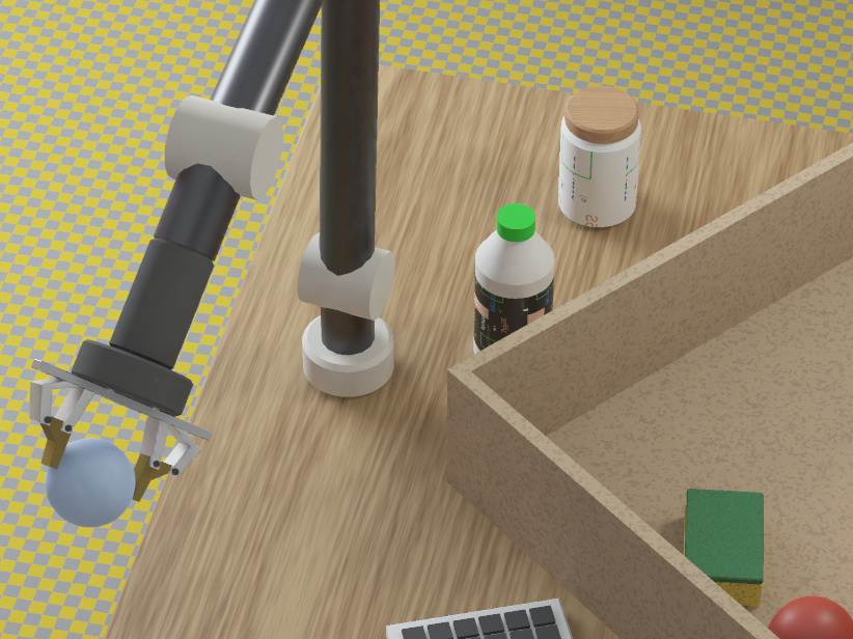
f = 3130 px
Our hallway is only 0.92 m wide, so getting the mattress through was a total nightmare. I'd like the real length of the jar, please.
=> ~0.12 m
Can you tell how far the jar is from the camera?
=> ~2.54 m
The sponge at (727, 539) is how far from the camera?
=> ~2.31 m
